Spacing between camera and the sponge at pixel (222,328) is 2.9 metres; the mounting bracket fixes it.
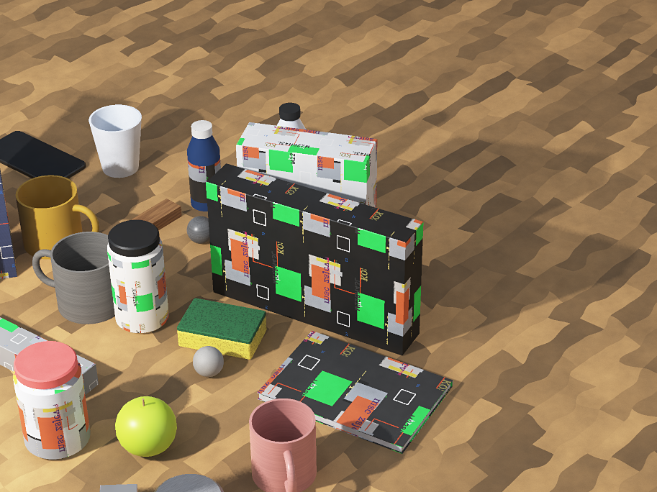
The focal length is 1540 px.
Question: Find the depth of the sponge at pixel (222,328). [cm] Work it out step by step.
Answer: Distance from the camera ≈ 290.0 cm (from the question)
There's nothing to calculate: the depth is 290.0 cm.
